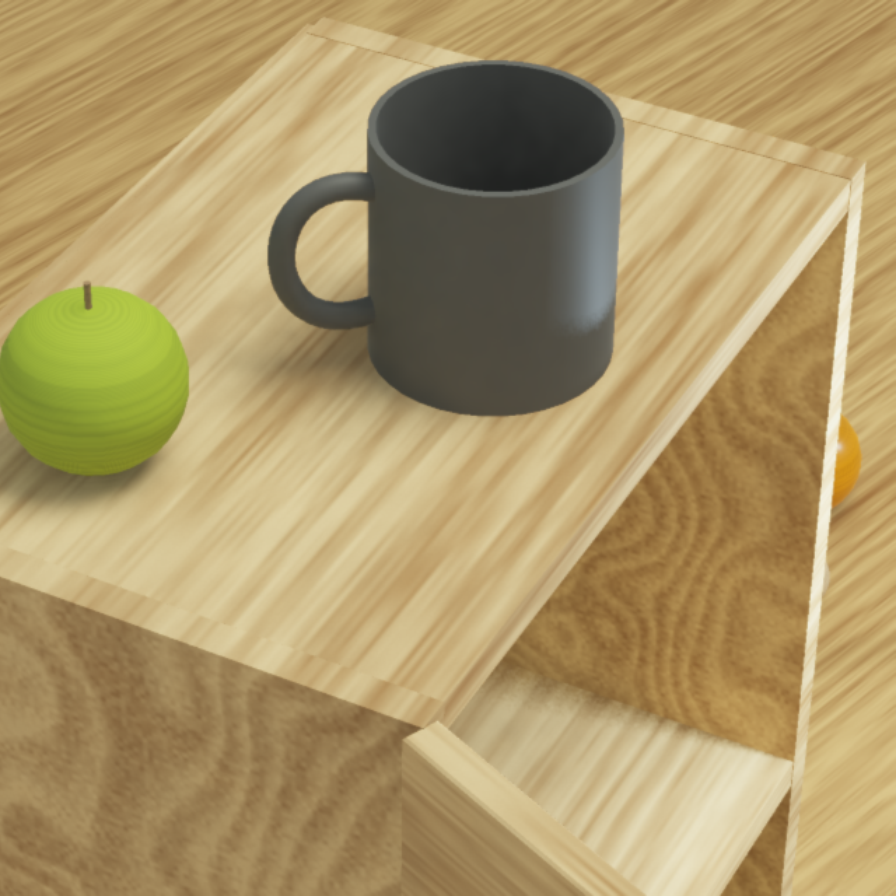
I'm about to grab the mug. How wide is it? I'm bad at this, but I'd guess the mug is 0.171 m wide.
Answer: Around 0.119 m.
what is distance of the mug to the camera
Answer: Around 1.156 m.
